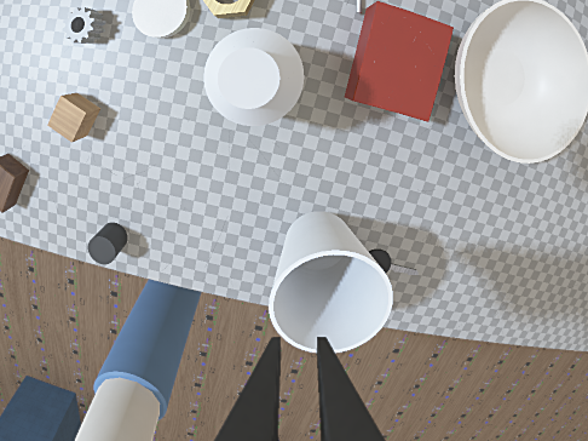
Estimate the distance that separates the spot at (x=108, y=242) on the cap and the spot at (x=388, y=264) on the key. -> 9.7 inches.
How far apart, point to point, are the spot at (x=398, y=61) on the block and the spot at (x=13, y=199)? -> 13.8 inches.
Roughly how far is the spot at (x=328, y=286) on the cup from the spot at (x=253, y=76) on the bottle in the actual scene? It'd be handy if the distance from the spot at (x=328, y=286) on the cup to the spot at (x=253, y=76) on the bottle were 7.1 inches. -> 7.8 inches.
